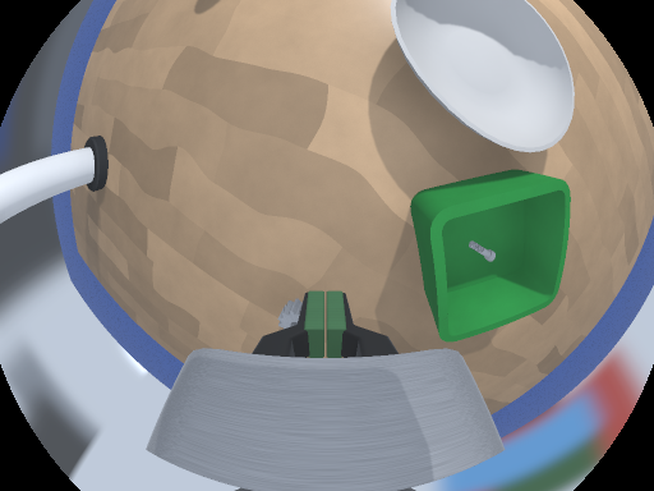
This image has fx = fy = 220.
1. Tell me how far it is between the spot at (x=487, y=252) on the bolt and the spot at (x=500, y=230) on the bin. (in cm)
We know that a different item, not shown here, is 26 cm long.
about 2 cm
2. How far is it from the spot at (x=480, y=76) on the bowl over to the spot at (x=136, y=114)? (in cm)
about 35 cm
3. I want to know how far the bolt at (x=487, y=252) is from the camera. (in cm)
about 15 cm
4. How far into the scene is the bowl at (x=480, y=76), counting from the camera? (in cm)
about 10 cm
